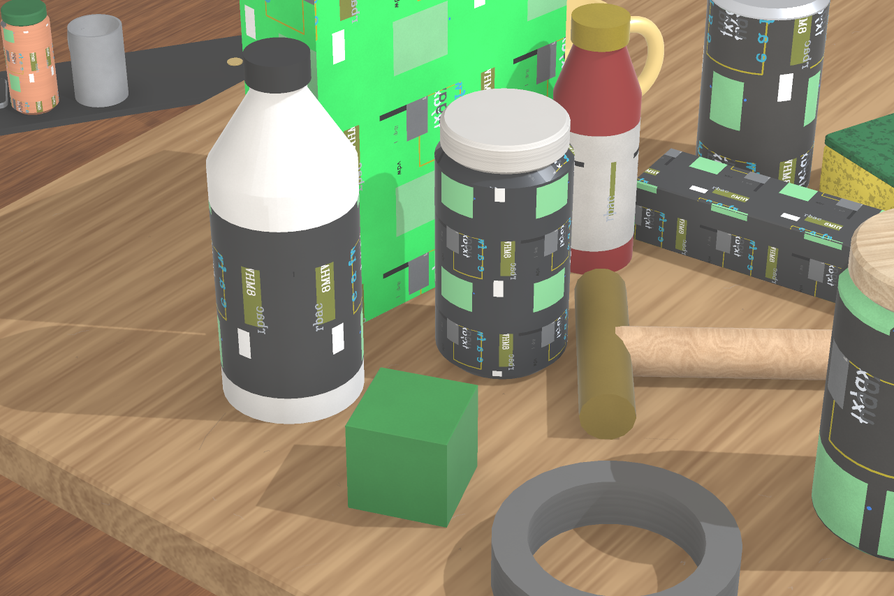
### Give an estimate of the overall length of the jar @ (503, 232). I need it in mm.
141mm

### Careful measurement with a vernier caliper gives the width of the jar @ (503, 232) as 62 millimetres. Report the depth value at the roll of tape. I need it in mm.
839mm

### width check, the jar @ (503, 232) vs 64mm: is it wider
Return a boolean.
False

